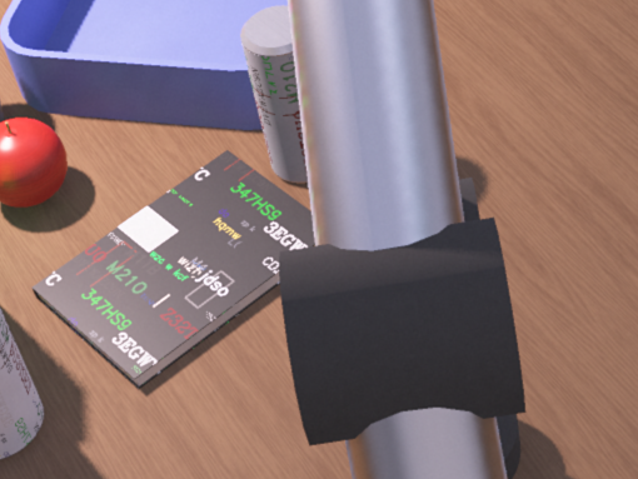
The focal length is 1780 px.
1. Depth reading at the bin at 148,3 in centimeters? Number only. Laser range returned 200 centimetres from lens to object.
200
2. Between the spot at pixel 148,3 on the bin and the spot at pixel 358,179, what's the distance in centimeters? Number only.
118.6
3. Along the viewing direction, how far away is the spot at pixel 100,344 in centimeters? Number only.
164.5
